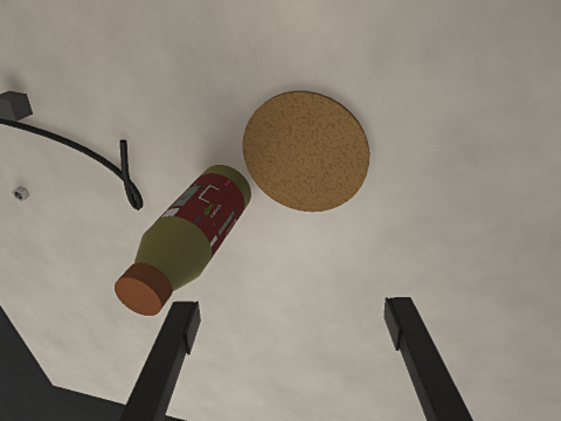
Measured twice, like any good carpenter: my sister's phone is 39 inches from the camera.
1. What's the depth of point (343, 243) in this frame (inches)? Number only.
12.7
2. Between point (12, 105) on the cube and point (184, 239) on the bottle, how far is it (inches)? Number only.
8.1
